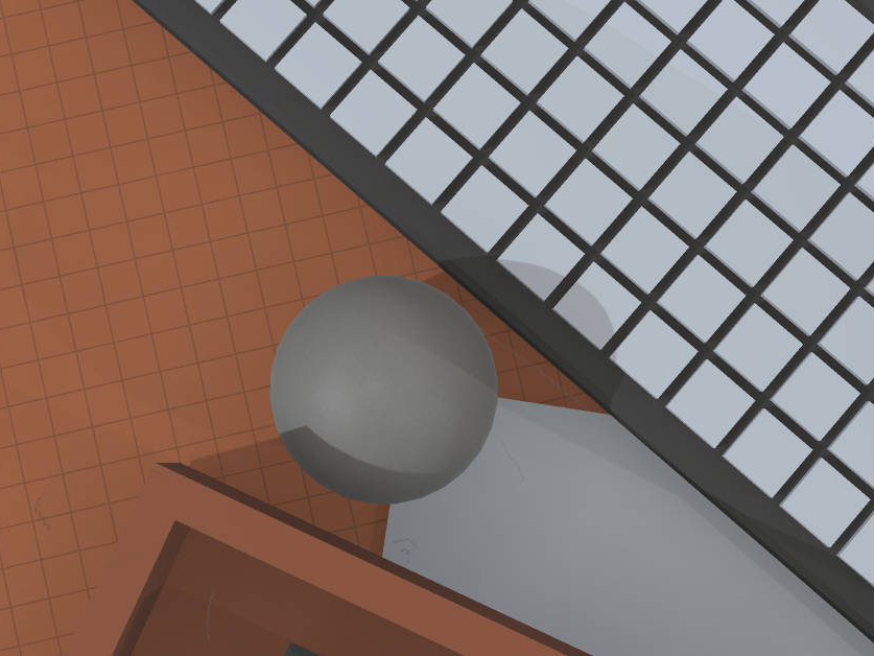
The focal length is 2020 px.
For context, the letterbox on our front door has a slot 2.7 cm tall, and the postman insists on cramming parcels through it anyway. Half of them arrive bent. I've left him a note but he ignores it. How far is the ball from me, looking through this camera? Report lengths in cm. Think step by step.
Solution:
Real span ≈ 5.5 cm
Endpoints: (270, 389), (497, 389)
Span in the image = 497 − 270 = 227 px
Depth = focal length × real span / span in the image = 2020 × 5.5 / 227 = 48.9 cm
